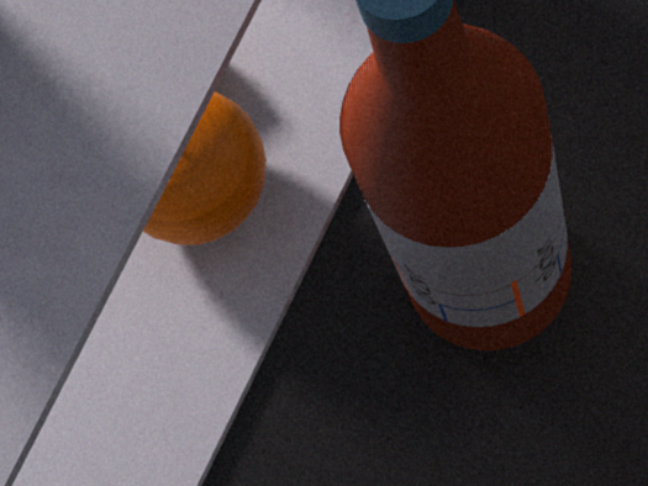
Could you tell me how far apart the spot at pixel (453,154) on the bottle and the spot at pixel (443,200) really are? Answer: 2.3 cm.
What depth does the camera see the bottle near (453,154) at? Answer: 62.2 cm.
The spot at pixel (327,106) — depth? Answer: 86.4 cm.
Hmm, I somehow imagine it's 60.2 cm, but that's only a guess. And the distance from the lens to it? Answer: 86.4 cm.
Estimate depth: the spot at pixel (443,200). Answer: 63.8 cm.
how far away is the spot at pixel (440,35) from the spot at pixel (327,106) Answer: 30 cm.
